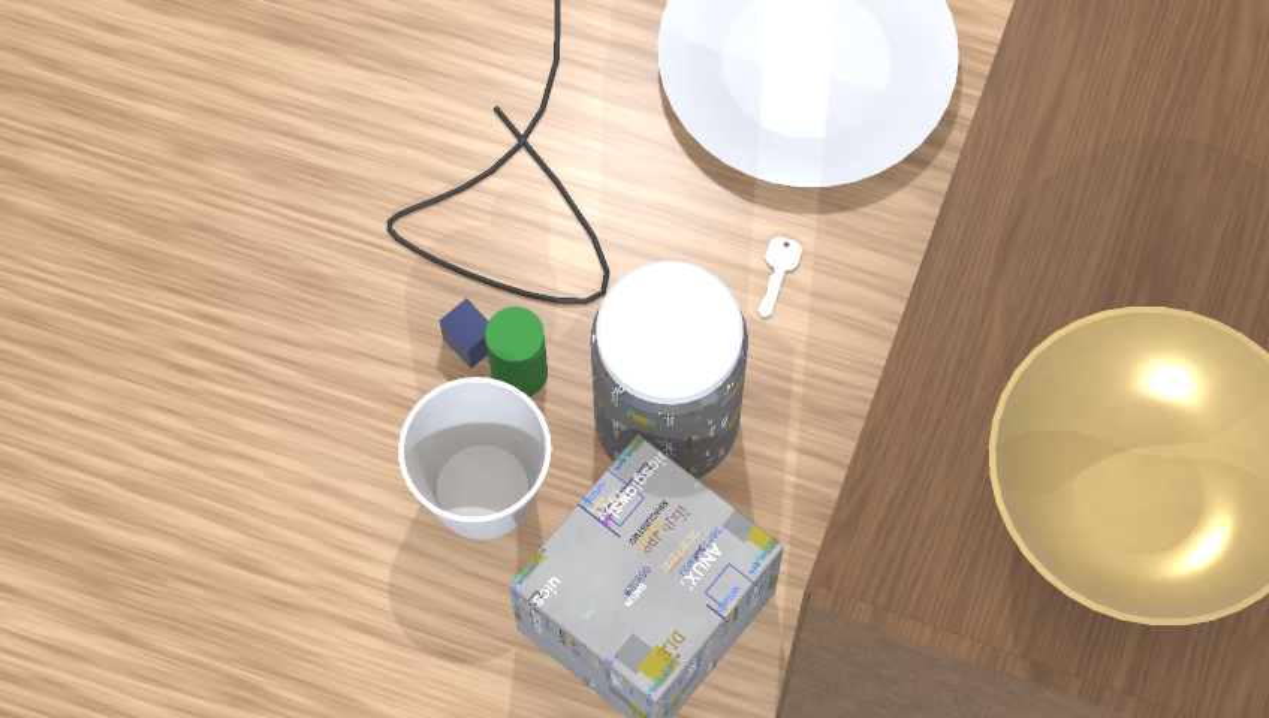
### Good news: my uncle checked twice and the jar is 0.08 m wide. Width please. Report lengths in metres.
0.08 m

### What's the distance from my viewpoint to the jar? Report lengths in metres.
About 1.31 m

